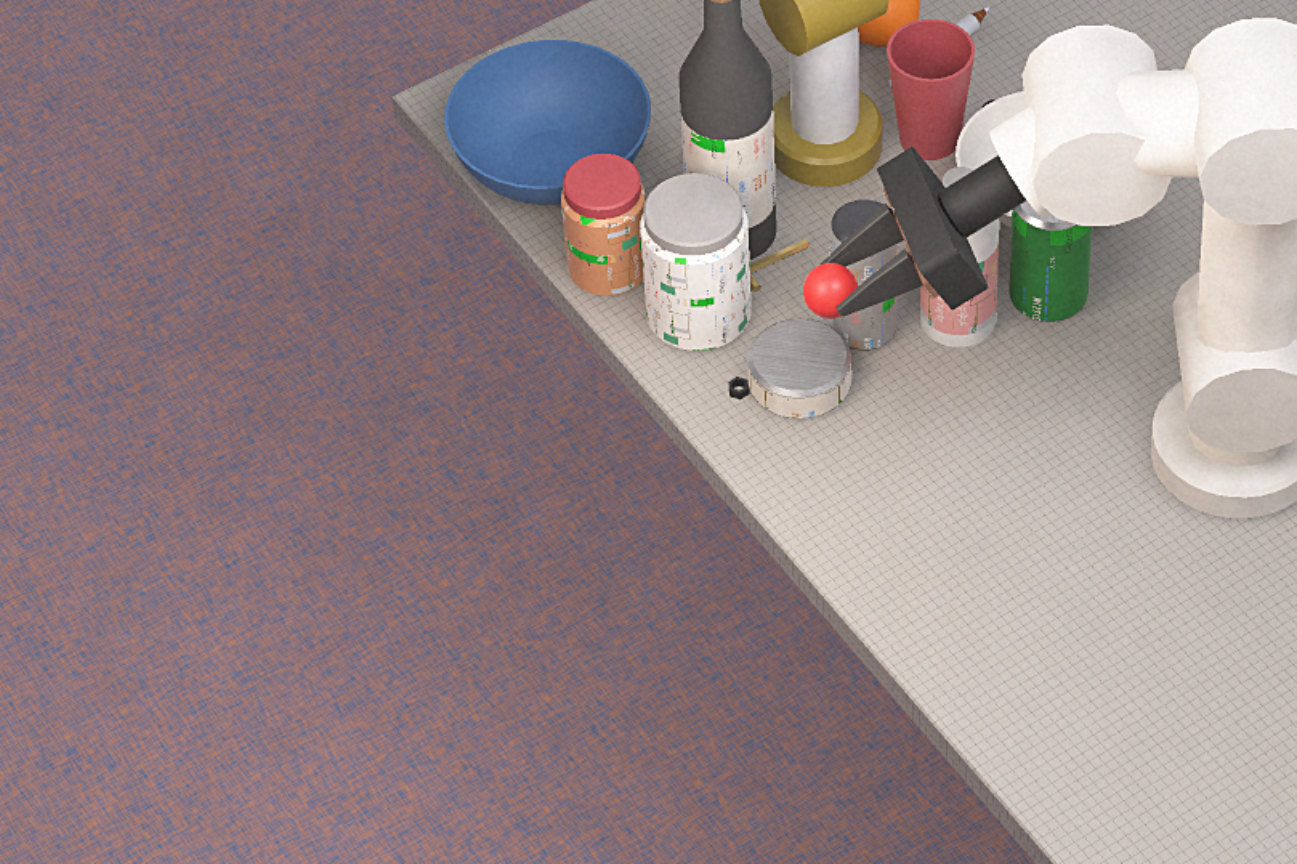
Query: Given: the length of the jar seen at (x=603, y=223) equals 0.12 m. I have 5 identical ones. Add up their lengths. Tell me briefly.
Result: It works out to 0.6 m.
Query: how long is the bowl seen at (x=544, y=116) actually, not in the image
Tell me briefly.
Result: Along its longest axis, the bowl seen at (x=544, y=116) measures 0.17 m.
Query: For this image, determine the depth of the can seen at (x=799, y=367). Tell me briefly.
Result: In camera coordinates, the can seen at (x=799, y=367) has a depth of 3.25 m.
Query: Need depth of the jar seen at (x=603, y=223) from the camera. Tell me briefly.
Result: The range from the camera to the jar seen at (x=603, y=223) is 3.27 m.
